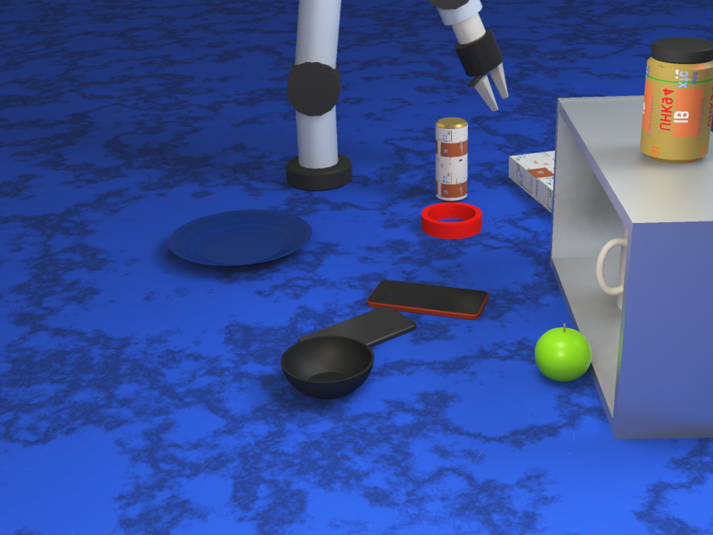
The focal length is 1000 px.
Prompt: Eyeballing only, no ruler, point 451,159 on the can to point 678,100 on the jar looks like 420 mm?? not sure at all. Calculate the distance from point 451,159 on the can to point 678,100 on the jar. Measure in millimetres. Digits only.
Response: 616

